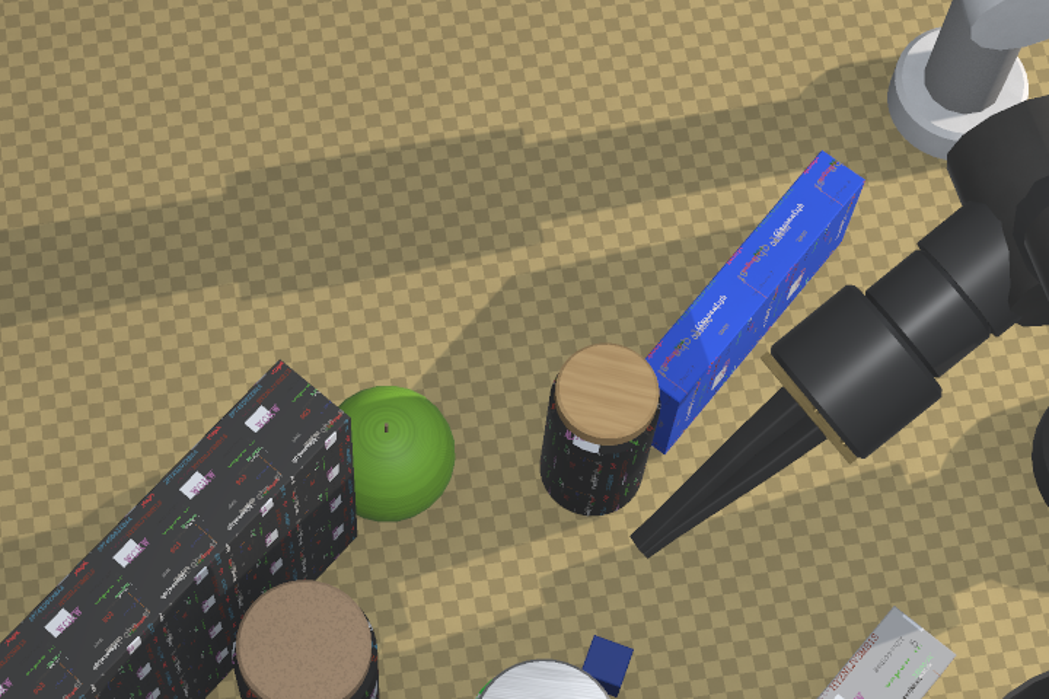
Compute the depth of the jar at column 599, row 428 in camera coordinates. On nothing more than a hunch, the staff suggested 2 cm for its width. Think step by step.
True span ≈ 6.2 cm
Edge pixels: (547, 421), (652, 437)
Apparent span = √((652 − 547)² + (437 − 421)²) = 106 px
Focal length ≈ 2350 px
Distance from the camera = focal length × true span / apparent span = 2350 × 6.2 / 106 = 137.5 cm
